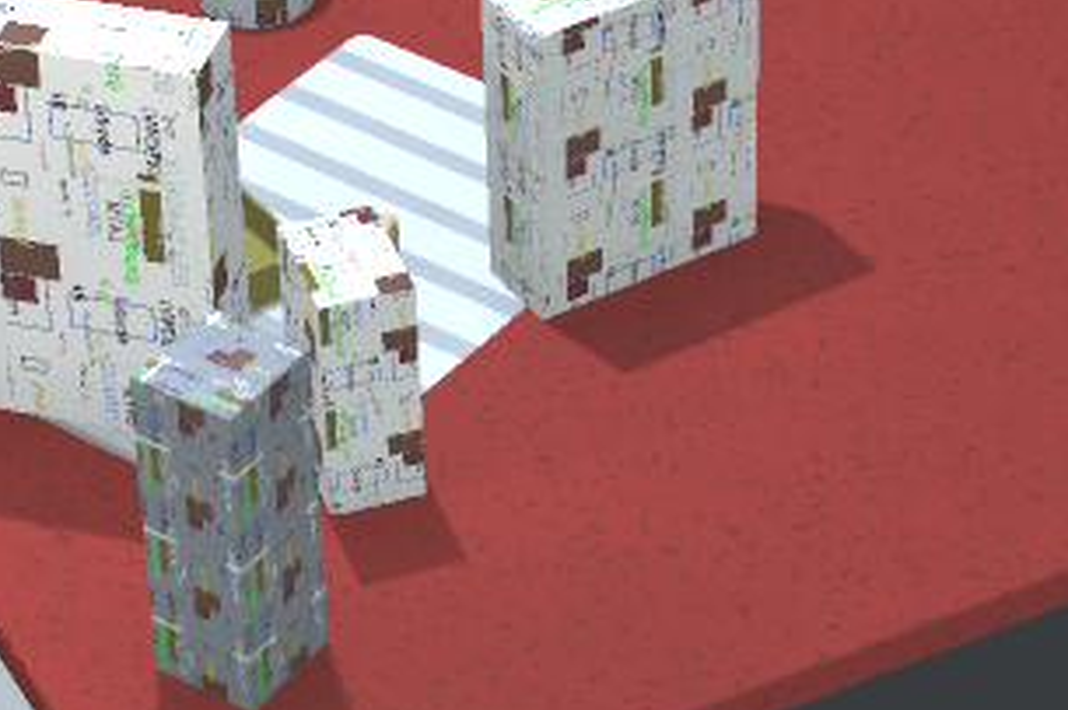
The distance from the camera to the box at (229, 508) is 263 centimeters.
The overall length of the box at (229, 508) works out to 24 centimeters.
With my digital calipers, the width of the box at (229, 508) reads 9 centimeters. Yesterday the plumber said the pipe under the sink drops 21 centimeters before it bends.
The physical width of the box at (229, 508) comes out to 9 centimeters.
